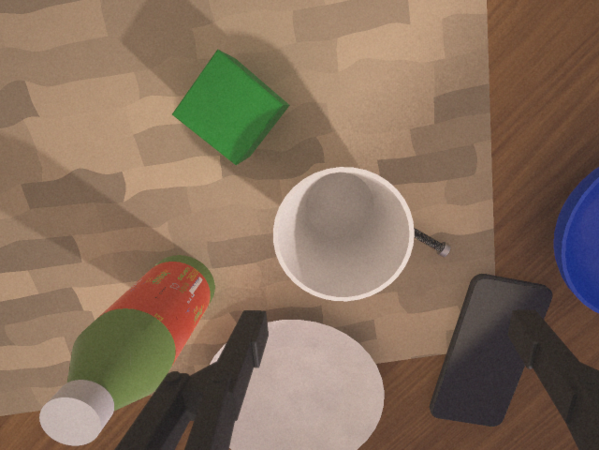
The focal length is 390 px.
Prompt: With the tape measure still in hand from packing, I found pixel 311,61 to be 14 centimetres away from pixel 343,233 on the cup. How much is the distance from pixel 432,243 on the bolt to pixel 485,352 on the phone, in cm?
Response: 12.3 centimetres

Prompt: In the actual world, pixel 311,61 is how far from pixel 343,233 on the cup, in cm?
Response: 14 centimetres

